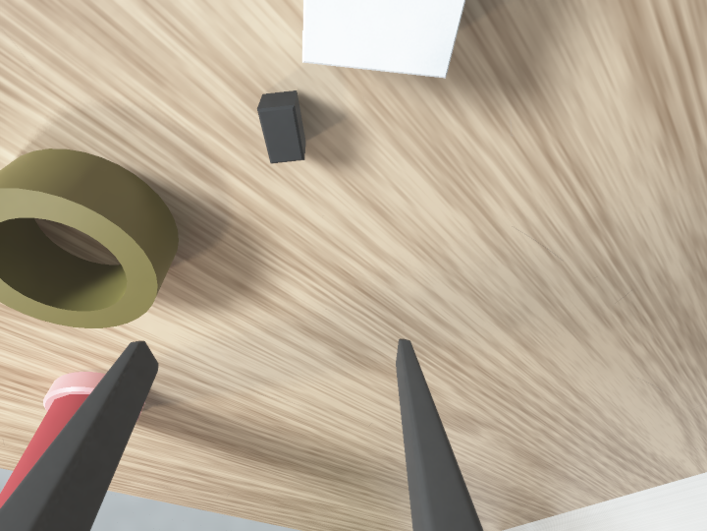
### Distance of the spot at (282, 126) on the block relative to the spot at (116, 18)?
9.6 centimeters

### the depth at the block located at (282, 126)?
20.2 centimeters

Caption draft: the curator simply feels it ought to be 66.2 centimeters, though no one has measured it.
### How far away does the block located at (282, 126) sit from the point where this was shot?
20.2 centimeters

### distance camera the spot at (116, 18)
18.9 centimeters

